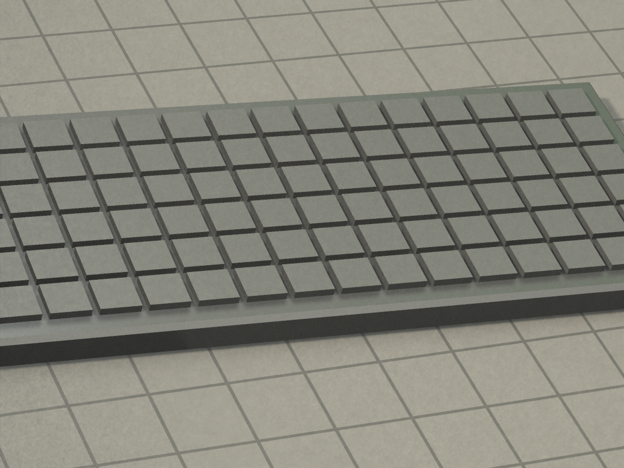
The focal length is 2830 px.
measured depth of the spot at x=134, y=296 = 1036 mm.
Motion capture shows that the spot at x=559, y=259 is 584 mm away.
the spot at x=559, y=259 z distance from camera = 584 mm.
